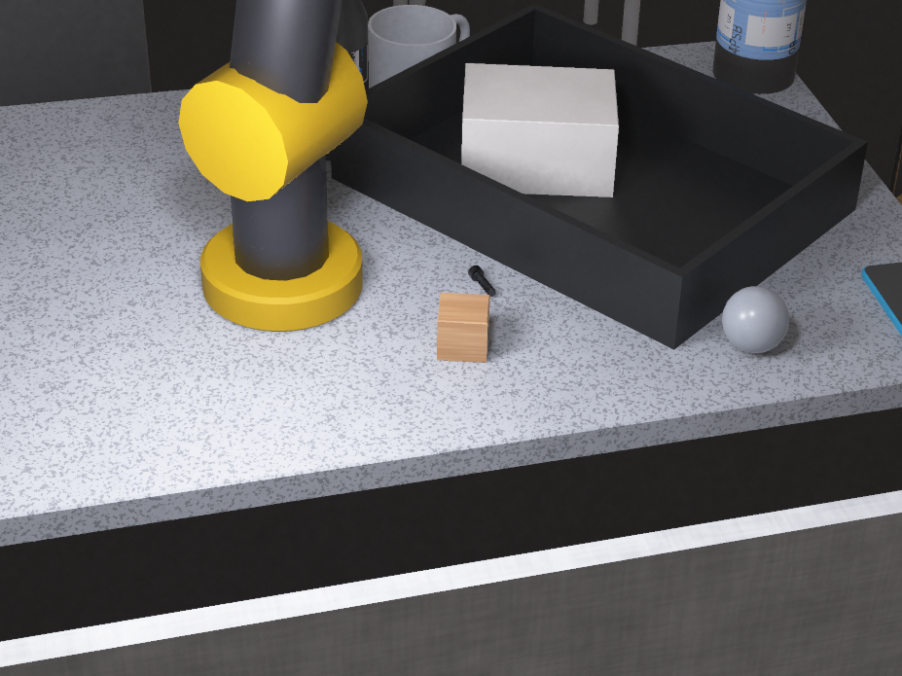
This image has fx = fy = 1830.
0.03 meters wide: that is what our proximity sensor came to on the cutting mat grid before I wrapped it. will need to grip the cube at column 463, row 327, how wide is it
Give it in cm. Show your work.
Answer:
Depth ≈ 149.9 cm
Edges: (437, 326), (487, 328)
Size in the image = √((487 - 437)² + (328 - 326)²) = 50 px
Real size = depth · size in the image / focal length = 149.9 · 50 / 1830 = 4.1 cm
